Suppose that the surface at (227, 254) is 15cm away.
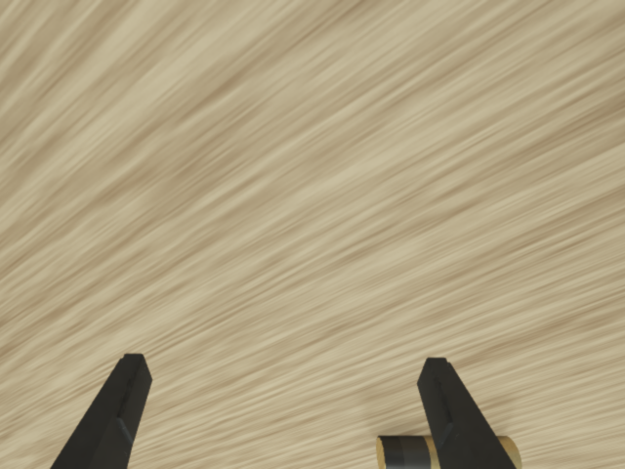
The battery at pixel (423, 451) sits 23cm from the camera.
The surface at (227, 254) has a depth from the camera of 15cm.
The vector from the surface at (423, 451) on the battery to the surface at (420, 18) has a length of 22.5cm.
